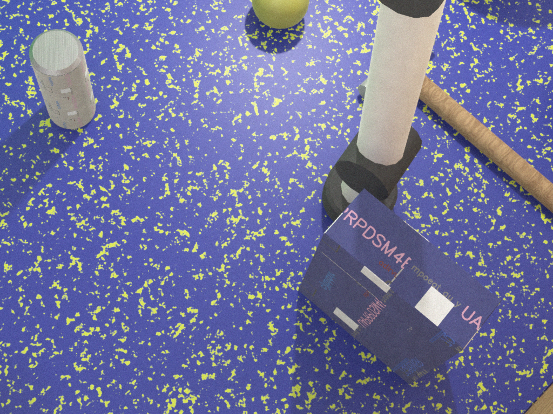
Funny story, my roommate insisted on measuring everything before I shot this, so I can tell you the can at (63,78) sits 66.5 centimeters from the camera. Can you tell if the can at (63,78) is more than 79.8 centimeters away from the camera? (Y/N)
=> N
